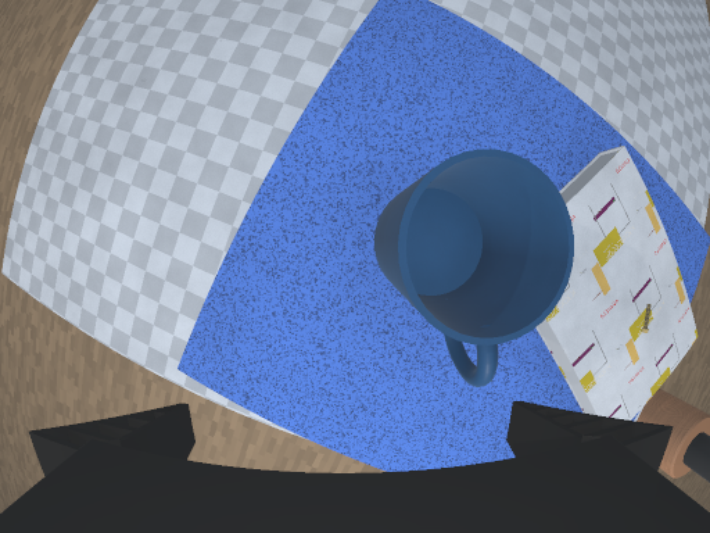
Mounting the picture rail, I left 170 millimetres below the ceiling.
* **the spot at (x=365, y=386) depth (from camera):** 240 millimetres.
